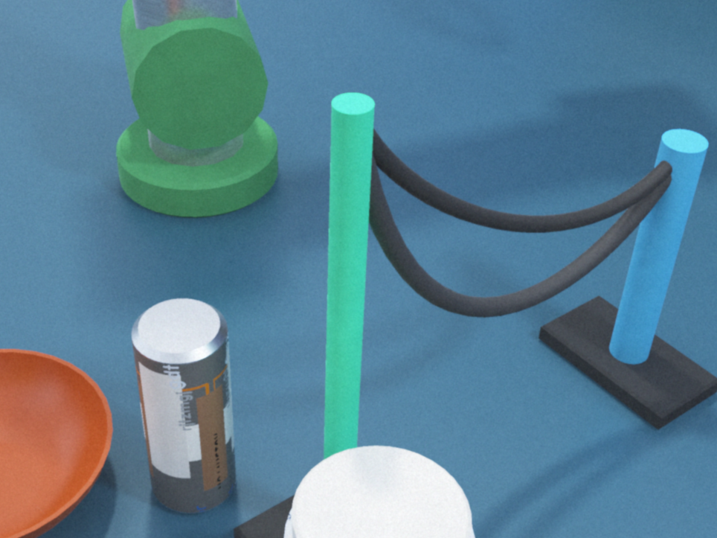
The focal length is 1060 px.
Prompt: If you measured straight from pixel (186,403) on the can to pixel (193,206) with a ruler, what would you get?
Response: approximately 320 millimetres

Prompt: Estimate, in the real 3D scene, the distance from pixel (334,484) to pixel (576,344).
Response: approximately 311 millimetres

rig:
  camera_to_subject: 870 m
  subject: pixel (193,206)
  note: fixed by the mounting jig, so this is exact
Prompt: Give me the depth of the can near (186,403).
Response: approximately 579 millimetres

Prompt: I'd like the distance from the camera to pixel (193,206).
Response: About 870 millimetres, going by the photo. Is 870 m a typo?

